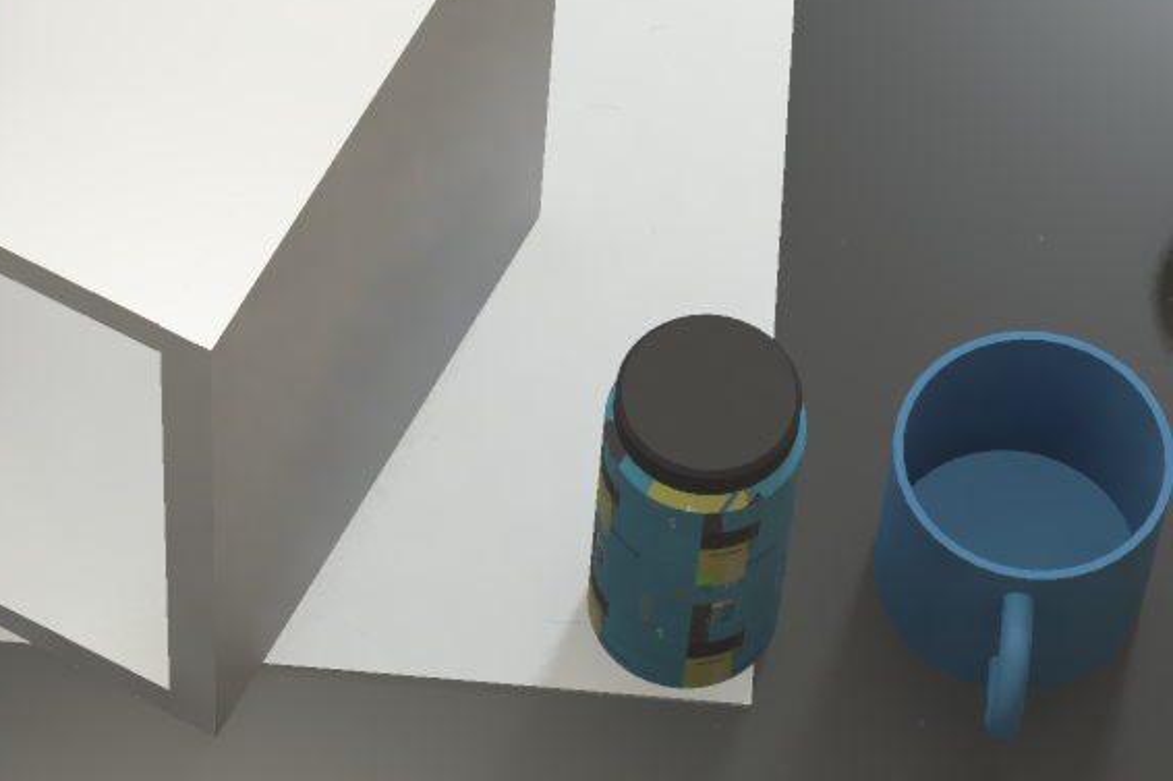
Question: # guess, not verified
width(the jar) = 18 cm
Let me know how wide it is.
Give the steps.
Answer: Depth ≈ 206.9 cm
Edges: (596, 491), (794, 511)
Size in the image = √((794 - 596)² + (511 - 491)²) = 199 px
Focal length ≈ 6610 px
Physical size = depth · size in the image / focal length = 206.9 · 199 / 6610 = 6.2 cm
